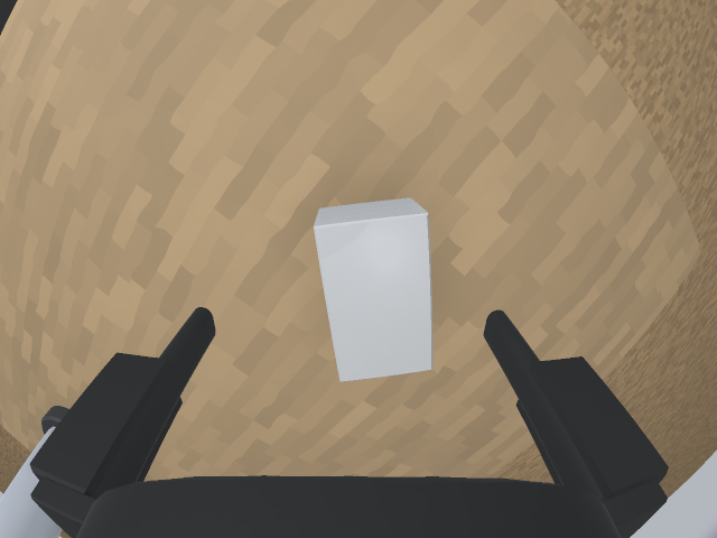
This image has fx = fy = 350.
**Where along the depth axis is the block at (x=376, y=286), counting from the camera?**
16.3 cm.

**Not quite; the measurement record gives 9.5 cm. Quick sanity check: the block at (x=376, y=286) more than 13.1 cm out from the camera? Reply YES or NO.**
NO.

